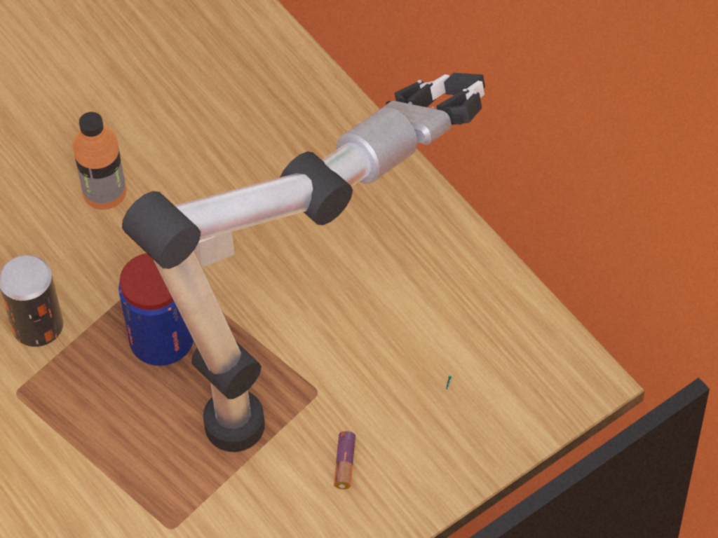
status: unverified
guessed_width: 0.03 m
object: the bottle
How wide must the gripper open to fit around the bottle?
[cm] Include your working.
Distance: about 304.2 cm
Edges: (76, 165), (120, 156)
Apparent size = sqrt((120 - 76)^2 + (165 - 156)^2) = 45 px
Focal length: about 2380 px
Physical size = distance * apparent size / focal length = 304.2 * 45 / 2380 = 5.8 cm
